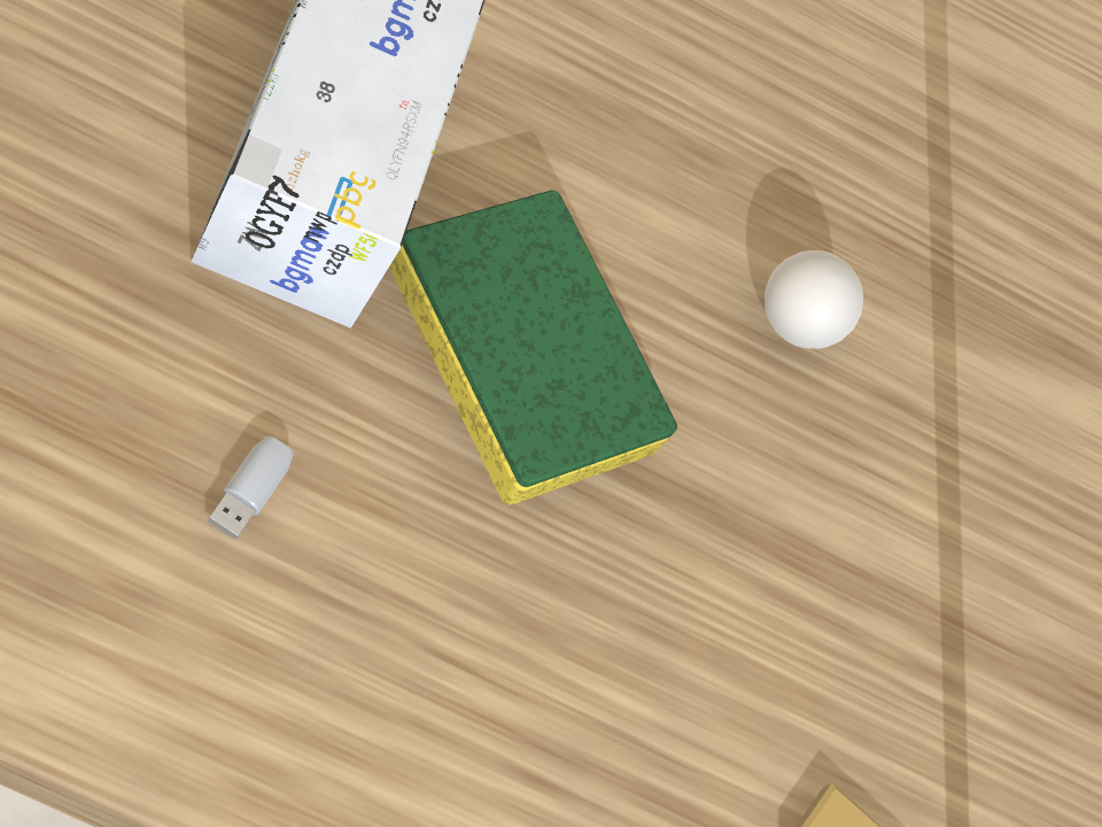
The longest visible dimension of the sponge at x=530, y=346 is 11.1 cm.
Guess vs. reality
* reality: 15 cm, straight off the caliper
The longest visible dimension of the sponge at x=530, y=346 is 15 cm.
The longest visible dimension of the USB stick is 5.3 cm.
